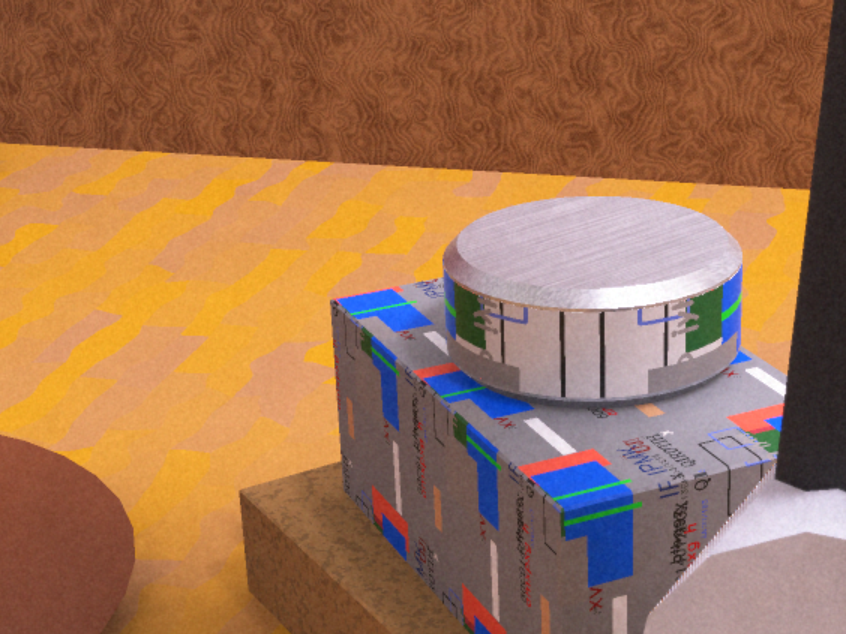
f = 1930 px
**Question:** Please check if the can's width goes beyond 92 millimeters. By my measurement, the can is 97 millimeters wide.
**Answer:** Yes.

